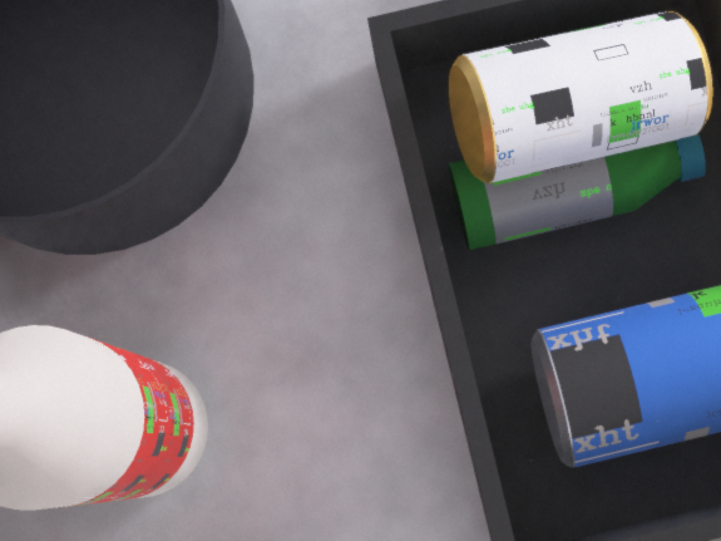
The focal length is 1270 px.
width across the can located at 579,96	6.3 cm.
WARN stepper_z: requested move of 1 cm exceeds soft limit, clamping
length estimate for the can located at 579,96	13.3 cm.
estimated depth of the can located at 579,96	61.9 cm.
